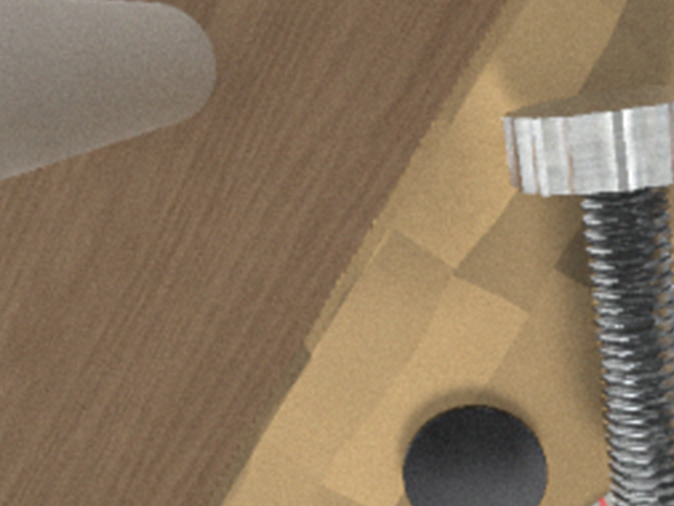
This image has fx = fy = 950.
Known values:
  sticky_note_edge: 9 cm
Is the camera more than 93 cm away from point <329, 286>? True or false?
False.
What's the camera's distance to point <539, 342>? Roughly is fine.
About 14 cm.
